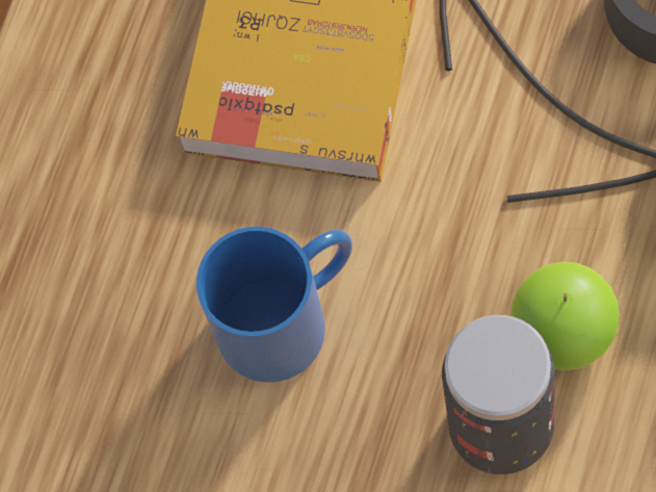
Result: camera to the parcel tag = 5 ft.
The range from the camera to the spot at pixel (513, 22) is 6 ft.
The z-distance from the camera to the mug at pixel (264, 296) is 5 ft.
